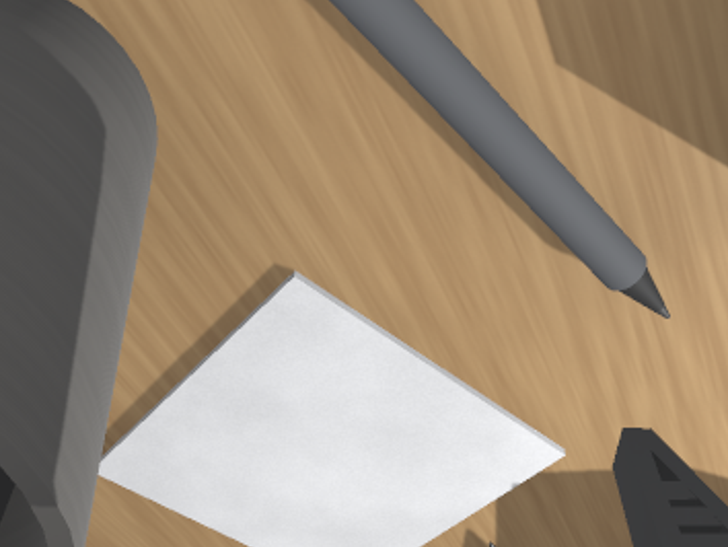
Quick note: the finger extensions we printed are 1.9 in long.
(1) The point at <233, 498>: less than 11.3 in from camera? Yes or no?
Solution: Yes.
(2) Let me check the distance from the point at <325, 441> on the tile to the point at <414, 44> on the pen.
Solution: Approx. 4.7 in.
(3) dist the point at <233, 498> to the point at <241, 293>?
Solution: Approx. 3.1 in.
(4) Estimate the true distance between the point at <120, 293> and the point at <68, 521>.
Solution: Approx. 1.6 in.
